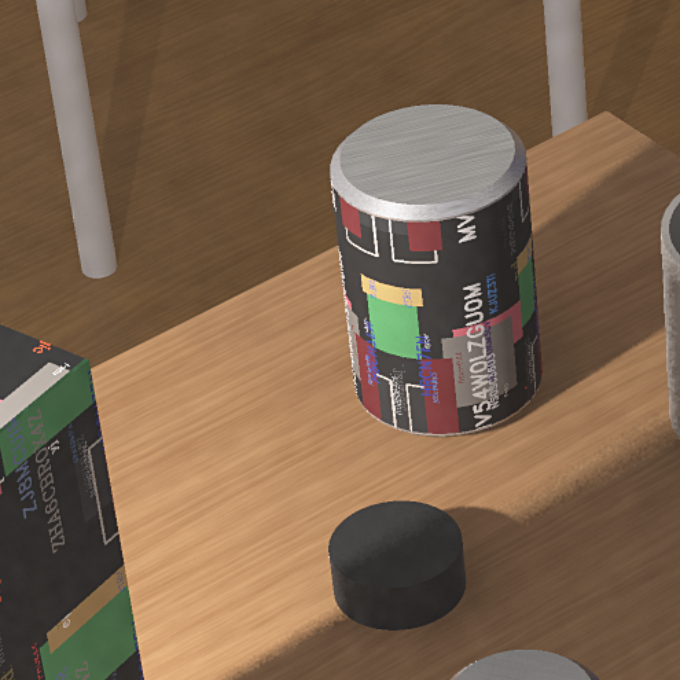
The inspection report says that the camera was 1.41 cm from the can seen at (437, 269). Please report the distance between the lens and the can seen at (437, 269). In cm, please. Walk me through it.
1.41 cm can't be right, so I'll go by the picture.
Physical span: about 12.7 cm
Edges: (423, 106), (448, 436)
Span in the image = sqrt((448 - 423)^2 + (436 - 106)^2) = 331 px
Focal length: about 3690 px
Depth = focal length * physical span / span in the image = 3690 * 12.7 / 331 = 141.6 cm
